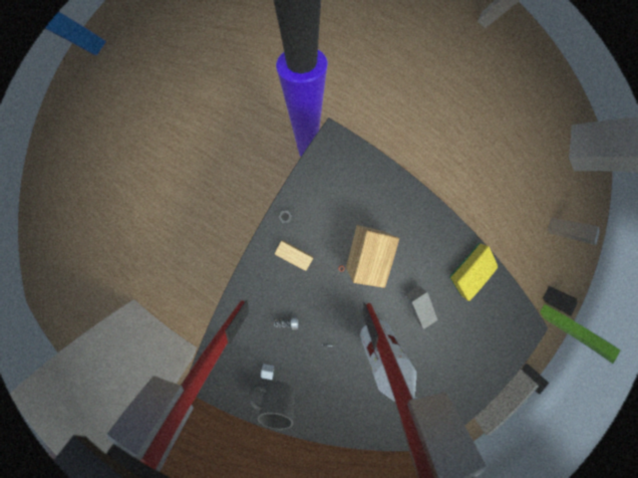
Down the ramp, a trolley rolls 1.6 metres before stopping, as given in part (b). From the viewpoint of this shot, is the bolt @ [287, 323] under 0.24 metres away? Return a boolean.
false

